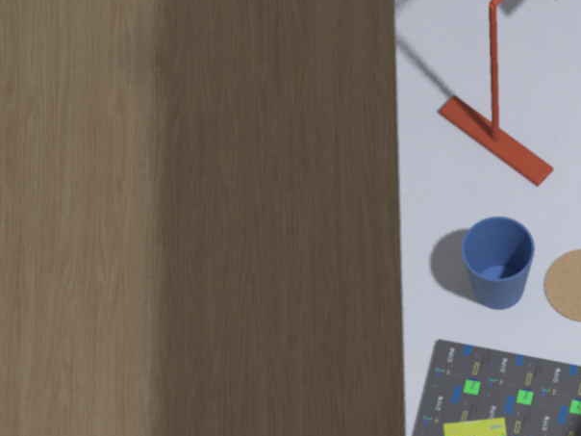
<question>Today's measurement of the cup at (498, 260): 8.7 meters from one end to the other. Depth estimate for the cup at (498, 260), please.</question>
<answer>4.57 meters</answer>
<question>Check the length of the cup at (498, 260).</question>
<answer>It looks closer to 0.11 meters, so I'd double-check that 8.7 meters.</answer>
